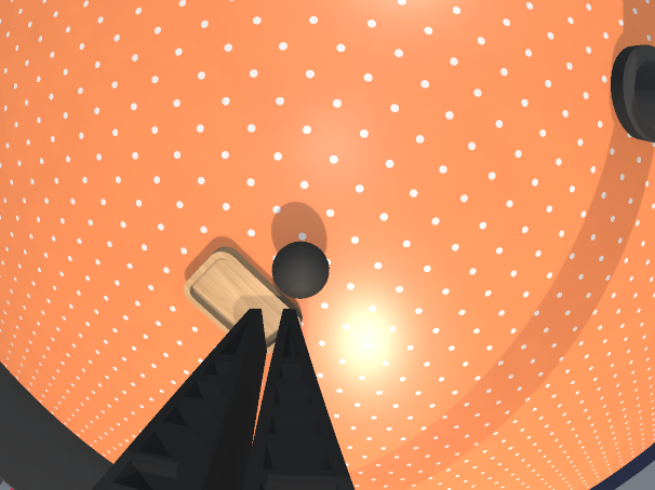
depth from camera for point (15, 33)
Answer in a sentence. The camera is separated from point (15, 33) by 20cm.
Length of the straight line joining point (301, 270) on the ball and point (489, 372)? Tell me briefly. Straight-line distance, point (301, 270) on the ball to point (489, 372): 23.4cm.
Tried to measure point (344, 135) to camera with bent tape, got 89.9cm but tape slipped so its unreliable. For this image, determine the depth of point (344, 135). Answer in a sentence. The camera is separated from point (344, 135) by 23.9cm.
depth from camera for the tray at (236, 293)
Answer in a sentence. The tray at (236, 293) is at a depth of 28.7cm.
